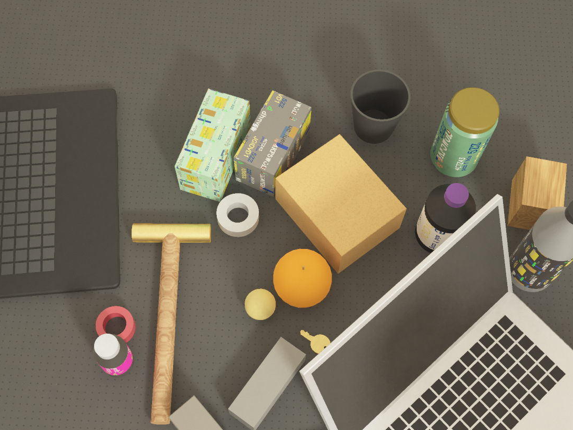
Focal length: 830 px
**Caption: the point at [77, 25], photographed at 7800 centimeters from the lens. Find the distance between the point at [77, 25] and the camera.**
7800 centimeters can't be right. It looks like about 135.2 centimeters.

